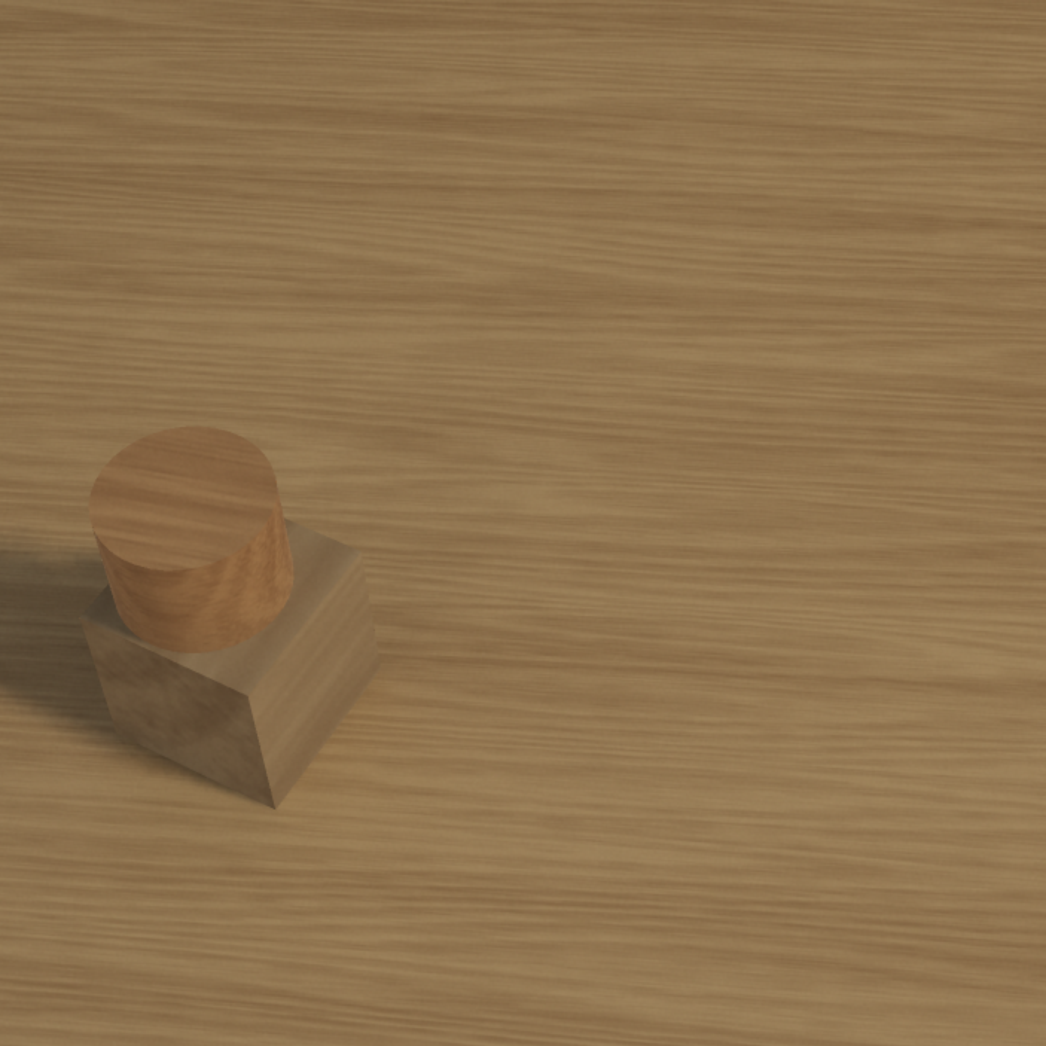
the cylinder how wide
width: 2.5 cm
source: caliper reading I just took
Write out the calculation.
True span: about 2.5 cm, as given
Answer: 2.5 cm
